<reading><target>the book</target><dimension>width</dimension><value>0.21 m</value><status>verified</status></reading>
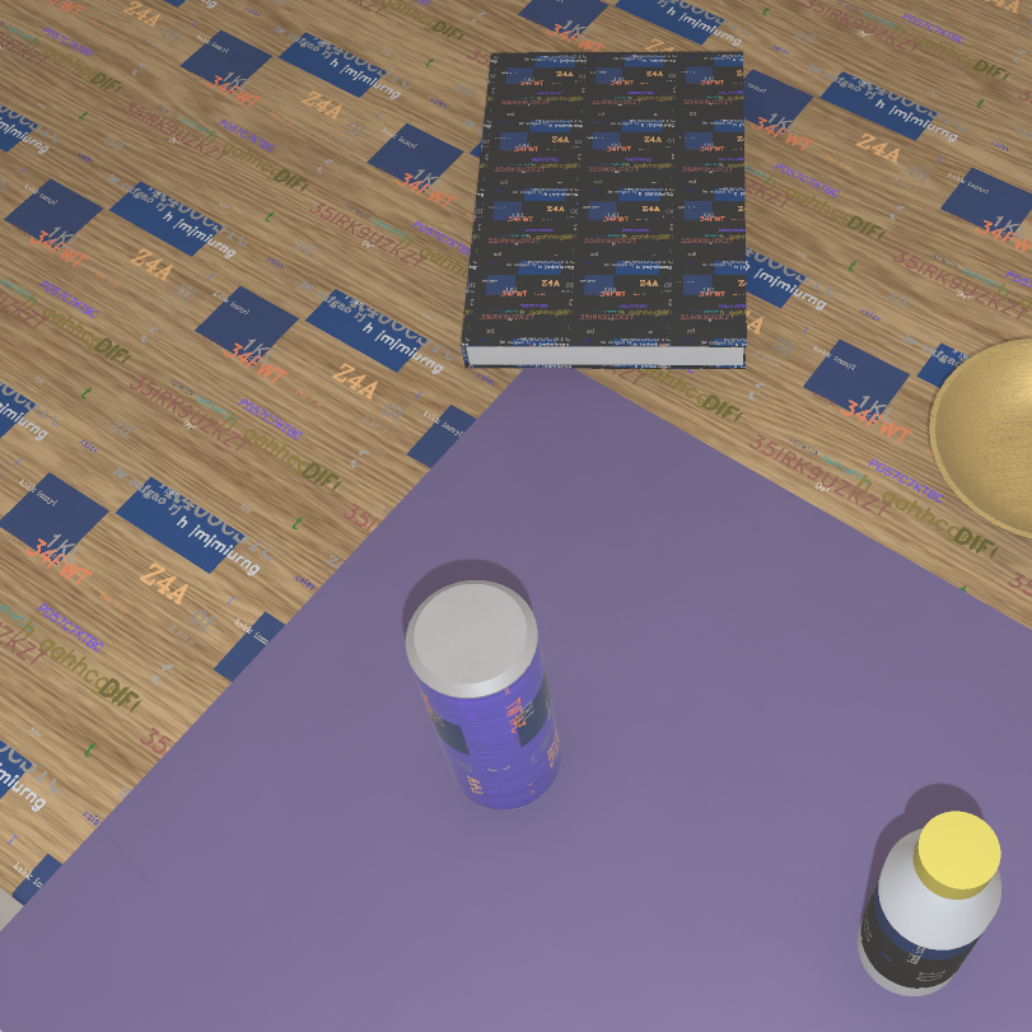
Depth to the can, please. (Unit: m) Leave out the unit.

0.755

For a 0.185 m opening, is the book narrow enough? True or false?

false

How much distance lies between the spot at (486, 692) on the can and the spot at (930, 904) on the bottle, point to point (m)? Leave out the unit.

0.254

